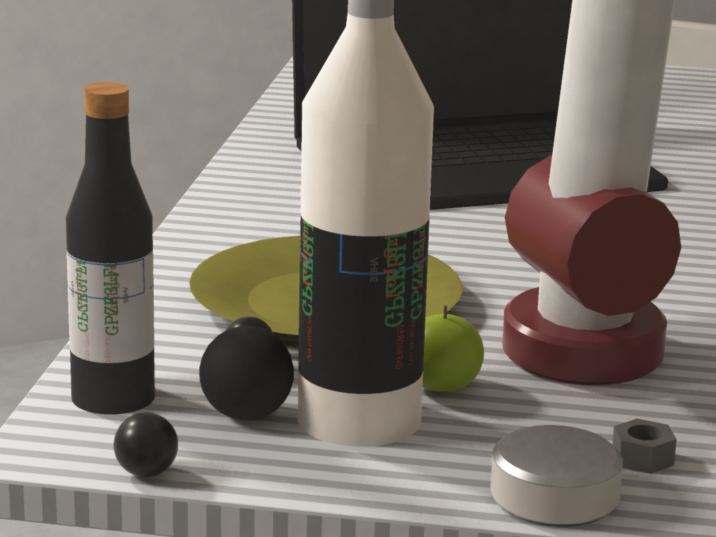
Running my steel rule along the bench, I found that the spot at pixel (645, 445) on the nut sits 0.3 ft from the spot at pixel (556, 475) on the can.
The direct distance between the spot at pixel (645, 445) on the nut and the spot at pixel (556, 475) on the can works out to 0.3 ft.
